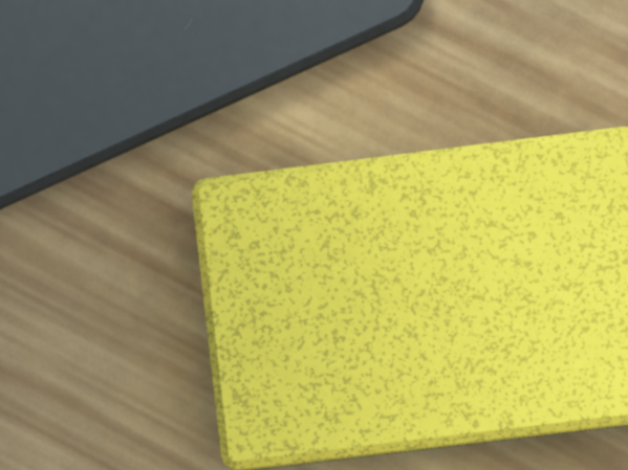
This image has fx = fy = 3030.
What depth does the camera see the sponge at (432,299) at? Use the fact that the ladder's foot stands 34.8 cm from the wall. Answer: 73.2 cm
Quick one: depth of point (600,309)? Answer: 72.9 cm
